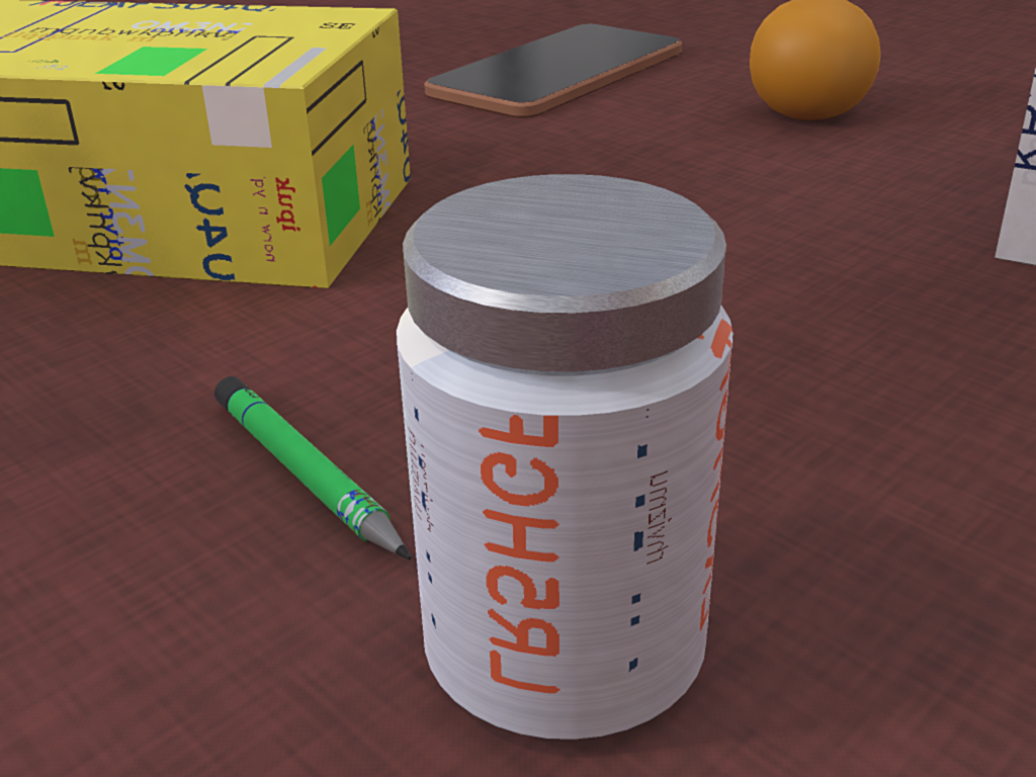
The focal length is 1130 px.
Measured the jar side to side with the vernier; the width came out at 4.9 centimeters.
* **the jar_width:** 4.9 centimeters.
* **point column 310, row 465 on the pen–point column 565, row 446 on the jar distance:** 11 centimeters.
